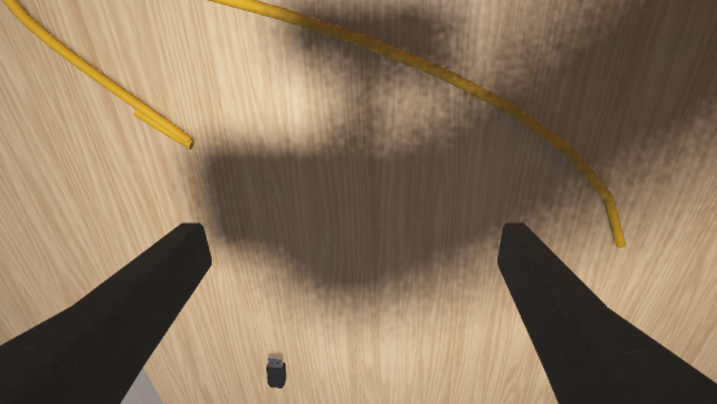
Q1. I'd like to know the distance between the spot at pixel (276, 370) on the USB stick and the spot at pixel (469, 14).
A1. 30.7 centimetres

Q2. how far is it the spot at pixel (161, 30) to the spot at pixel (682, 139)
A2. 30.6 centimetres

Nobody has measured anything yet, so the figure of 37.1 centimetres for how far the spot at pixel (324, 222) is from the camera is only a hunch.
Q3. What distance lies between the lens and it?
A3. 25.2 centimetres

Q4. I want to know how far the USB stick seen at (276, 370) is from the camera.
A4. 31.9 centimetres

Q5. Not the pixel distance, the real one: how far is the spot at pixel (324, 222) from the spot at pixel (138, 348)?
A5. 16.6 centimetres

